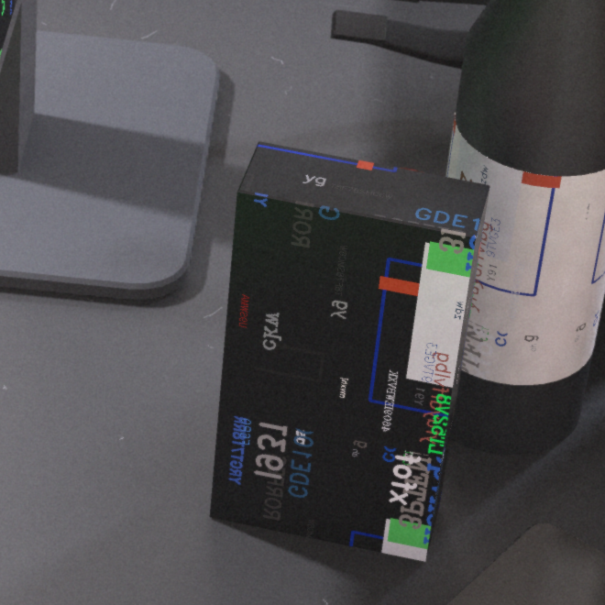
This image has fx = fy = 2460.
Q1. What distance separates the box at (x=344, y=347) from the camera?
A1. The z-distance from the camera to the box at (x=344, y=347) is 0.975 metres.

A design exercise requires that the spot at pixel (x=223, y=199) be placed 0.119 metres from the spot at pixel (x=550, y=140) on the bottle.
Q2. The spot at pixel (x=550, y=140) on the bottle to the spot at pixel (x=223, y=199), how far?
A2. A straight line from the spot at pixel (x=550, y=140) on the bottle to the spot at pixel (x=223, y=199) would be 0.277 metres long.

